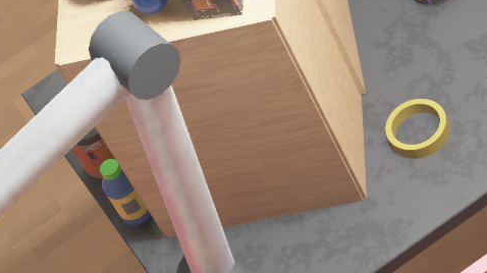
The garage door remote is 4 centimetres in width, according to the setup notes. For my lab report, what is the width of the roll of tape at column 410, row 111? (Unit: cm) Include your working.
Distance ≈ 334.0 cm
Endpoints: (389, 141), (445, 116)
Span in the image = sqrt((445 - 389)^2 + (141 - 116)^2) = 61 px
Focal length ≈ 2210 px
True span = distance * span in the image / focal length = 334.0 * 61 / 2210 = 9.2 cm
